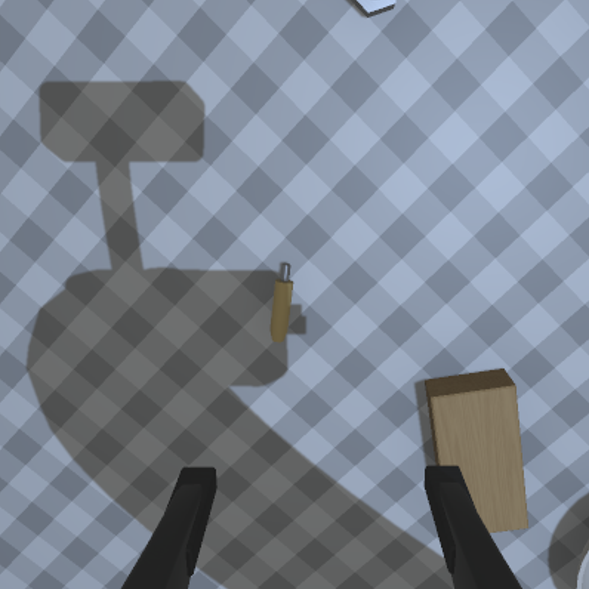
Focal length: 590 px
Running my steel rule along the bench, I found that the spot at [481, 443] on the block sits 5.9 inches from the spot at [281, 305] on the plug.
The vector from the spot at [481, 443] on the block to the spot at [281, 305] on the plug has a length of 5.9 inches.
